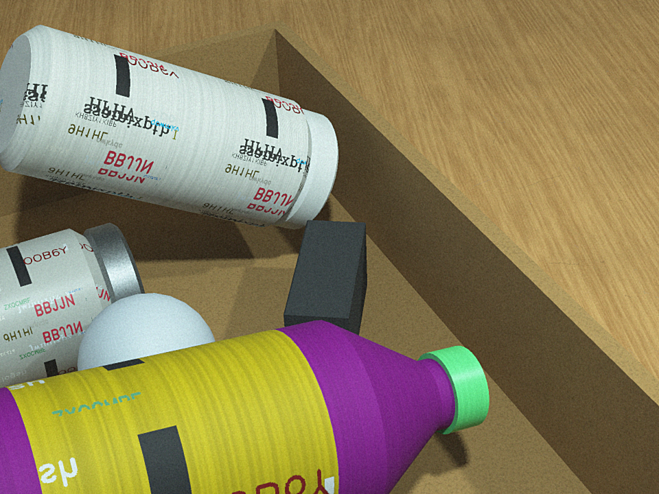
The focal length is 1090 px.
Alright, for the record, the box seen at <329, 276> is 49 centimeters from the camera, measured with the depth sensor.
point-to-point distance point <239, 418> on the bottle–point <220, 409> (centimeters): 0.6
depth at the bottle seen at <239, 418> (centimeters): 33.2
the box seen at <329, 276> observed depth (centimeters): 49
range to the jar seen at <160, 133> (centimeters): 46.7
